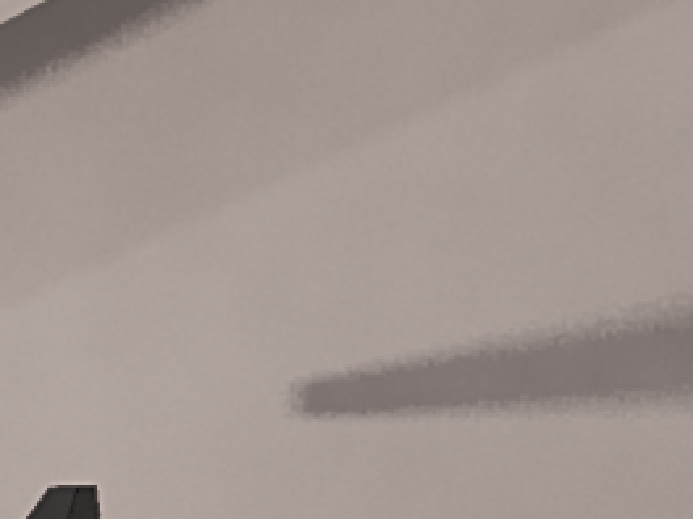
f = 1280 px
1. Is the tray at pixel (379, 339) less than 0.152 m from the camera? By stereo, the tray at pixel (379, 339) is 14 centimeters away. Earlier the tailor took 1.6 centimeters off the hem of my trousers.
Yes
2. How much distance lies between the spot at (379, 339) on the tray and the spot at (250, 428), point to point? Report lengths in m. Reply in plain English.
0.019 m
